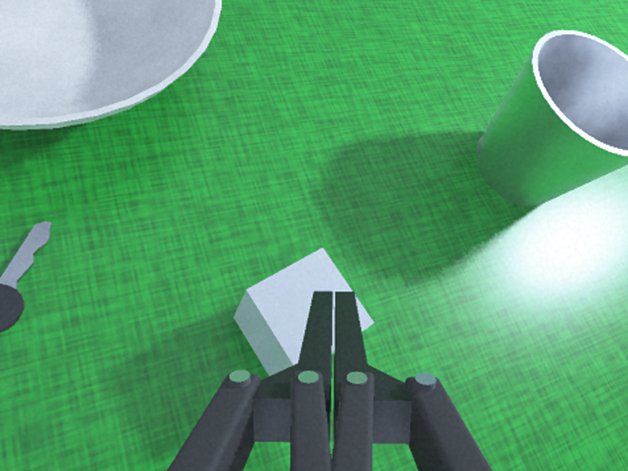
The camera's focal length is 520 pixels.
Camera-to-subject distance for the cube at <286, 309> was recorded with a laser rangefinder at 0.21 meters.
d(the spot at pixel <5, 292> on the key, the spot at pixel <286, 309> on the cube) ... 0.12 meters.
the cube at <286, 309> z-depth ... 0.21 meters.
